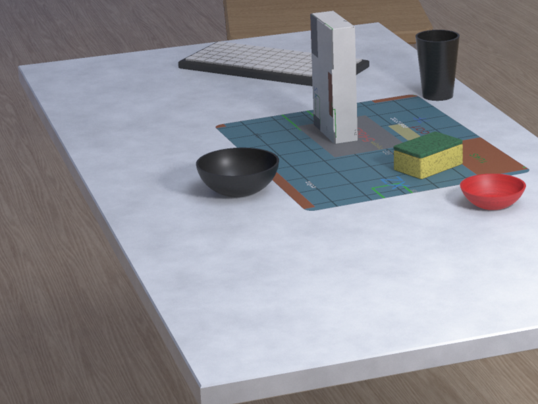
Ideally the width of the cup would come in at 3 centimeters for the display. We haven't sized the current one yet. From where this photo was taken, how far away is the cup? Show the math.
Physical size ≈ 5.8 cm
Edge pixels: (419, 65), (456, 65)
Size in the image = 456 − 419 = 37 px
Focal length ≈ 1700 px
Distance from the camera = focal length × physical size ÷ size in the image = 1700 × 5.8 ÷ 37 = 266.5 cm
